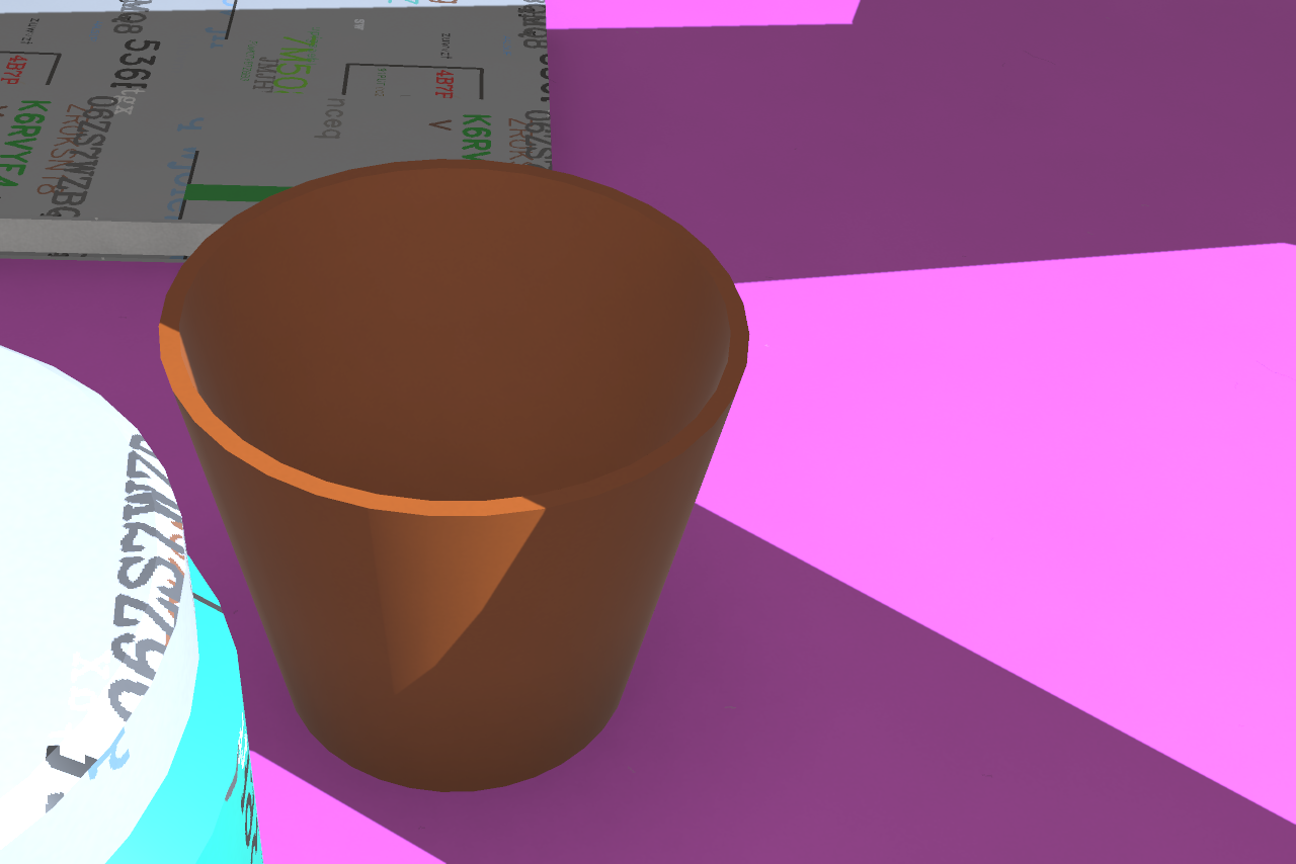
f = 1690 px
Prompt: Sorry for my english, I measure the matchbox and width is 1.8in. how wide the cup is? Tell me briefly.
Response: I'd estimate 3.4in.

